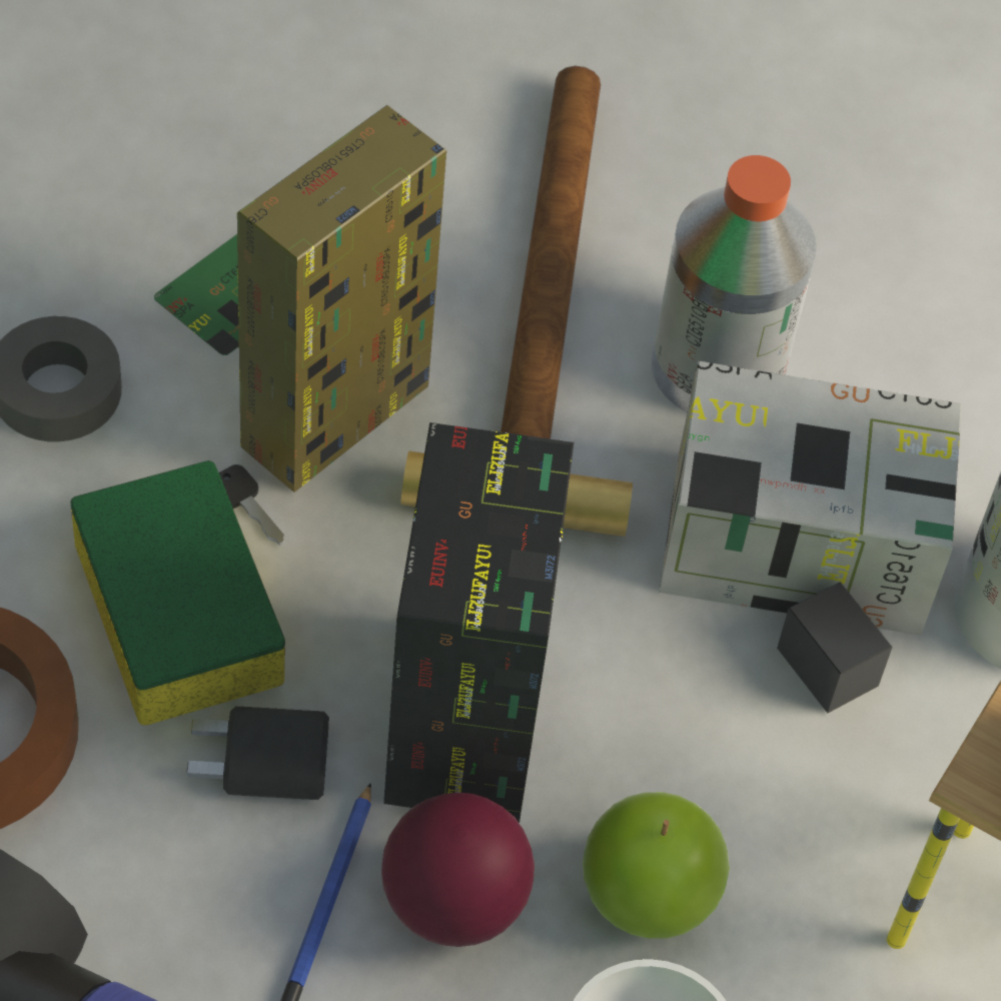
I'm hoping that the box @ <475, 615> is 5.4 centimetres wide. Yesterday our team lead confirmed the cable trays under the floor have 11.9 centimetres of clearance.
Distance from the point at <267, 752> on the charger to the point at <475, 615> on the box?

16.8 centimetres

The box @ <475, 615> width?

6.2 centimetres

